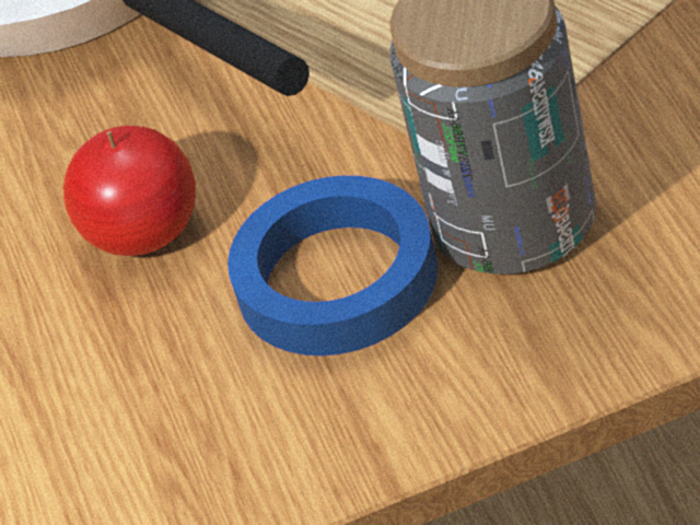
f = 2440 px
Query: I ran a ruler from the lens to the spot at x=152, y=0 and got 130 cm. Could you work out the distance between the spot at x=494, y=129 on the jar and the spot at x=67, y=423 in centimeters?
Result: Straight line: 25.1 cm.
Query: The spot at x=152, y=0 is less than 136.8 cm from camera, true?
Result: Yes
